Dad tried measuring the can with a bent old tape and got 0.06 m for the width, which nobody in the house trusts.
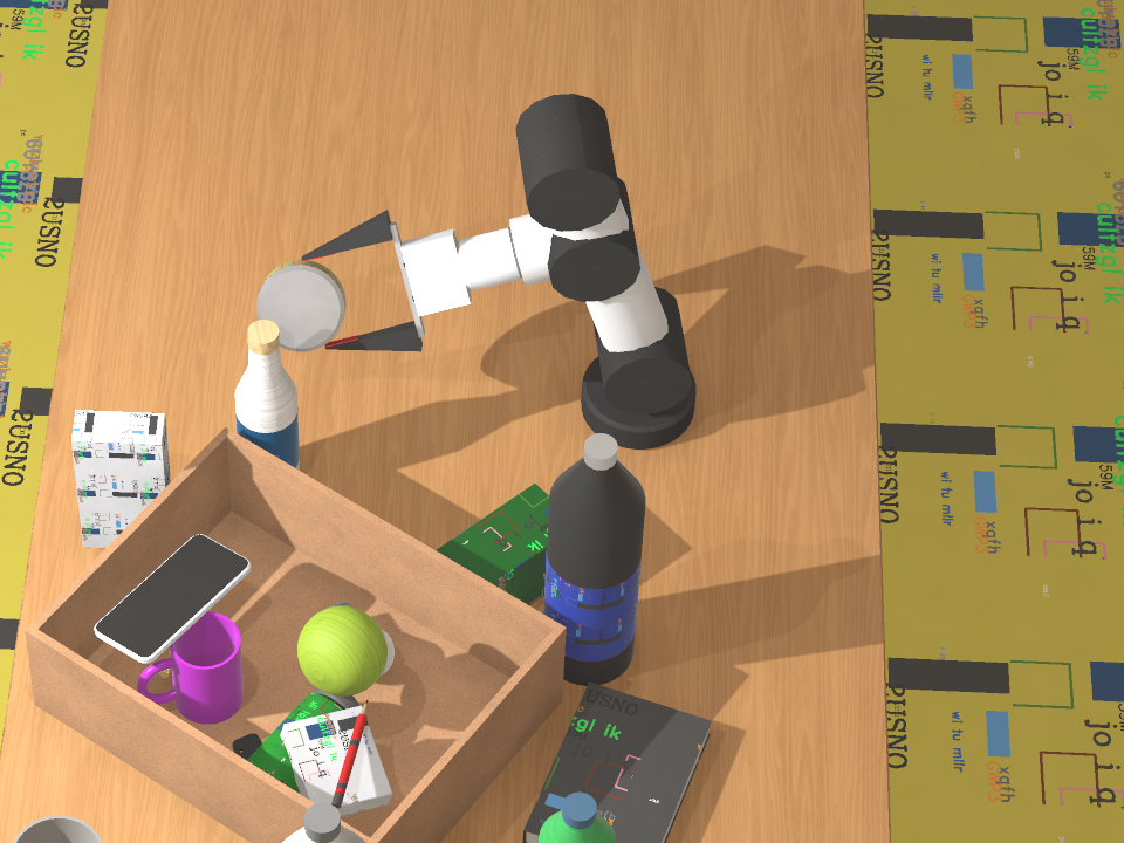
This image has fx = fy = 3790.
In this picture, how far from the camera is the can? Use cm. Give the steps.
Actual size ~ 7.2 cm
Endpoints: (277, 324), (336, 278)
Apparent size = sqrt((336 - 277)**2 + (324 - 278)**2) = 75 px
Depth = focal length * actual size / apparent size = 3790 * 7.2 / 75 = 363.8 cm
